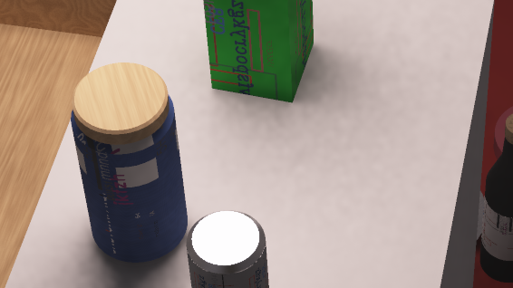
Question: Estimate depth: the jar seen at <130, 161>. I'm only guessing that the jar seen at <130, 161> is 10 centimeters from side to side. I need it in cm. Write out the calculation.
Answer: Physical size ≈ 7.1 cm
Opposite edges: (81, 171), (179, 153)
Size in pixels = √((179 - 81)² + (171 - 153)²) = 100 px
Focal length ≈ 1750 px
Depth = focal length · physical size / size in pixels = 1750 · 7.1 / 100 = 124.2 cm
